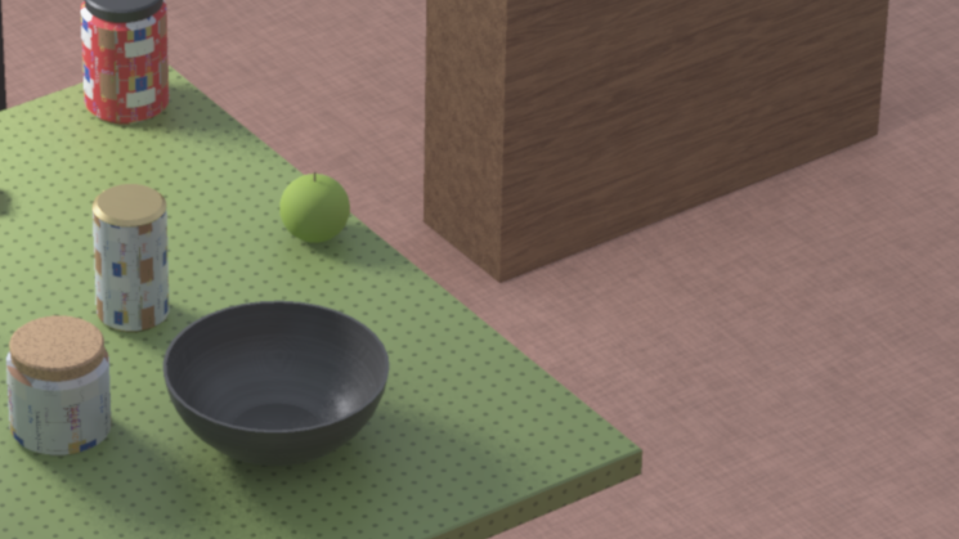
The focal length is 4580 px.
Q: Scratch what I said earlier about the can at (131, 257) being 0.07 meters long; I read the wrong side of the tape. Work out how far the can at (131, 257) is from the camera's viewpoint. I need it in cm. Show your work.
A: True span ≈ 13.3 cm
Opposite edges: (129, 184), (133, 331)
Apparent span = √((133 - 129)² + (331 - 184)²) = 147 px
Distance = focal length · true span / apparent span = 4580 · 13.3 / 147 = 414.4 cm
